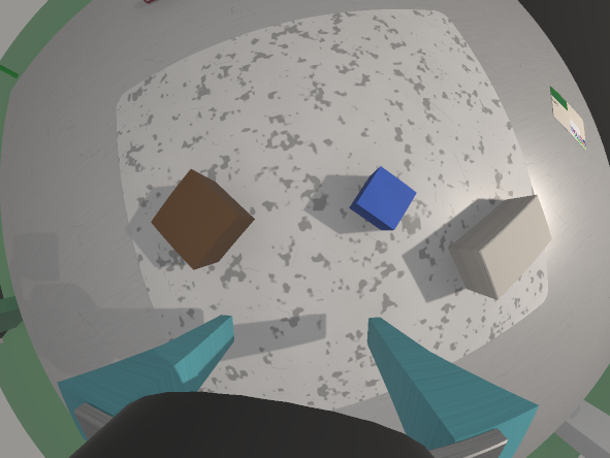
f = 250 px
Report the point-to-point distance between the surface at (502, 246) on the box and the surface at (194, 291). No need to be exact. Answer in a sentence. The straight-line distance between the surface at (502, 246) on the box and the surface at (194, 291) is 21 centimeters.
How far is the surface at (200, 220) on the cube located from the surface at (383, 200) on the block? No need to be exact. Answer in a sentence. Measured point to point, the surface at (200, 220) on the cube and the surface at (383, 200) on the block are 10 centimeters apart.
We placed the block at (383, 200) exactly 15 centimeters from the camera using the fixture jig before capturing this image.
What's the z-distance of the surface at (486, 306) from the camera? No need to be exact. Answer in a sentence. In camera coordinates, the surface at (486, 306) has a depth of 18 centimeters.
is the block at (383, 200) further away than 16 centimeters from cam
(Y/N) N.
